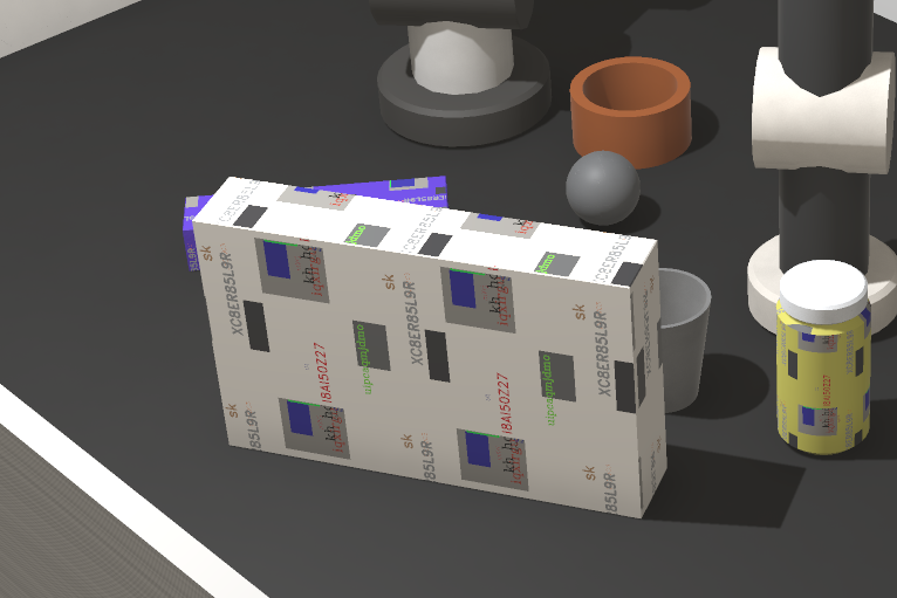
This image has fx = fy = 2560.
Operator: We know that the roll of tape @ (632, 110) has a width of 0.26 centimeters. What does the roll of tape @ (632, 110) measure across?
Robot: I think there's been a mix-up: it looks like 9 centimeters, not 0.26 centimeters.
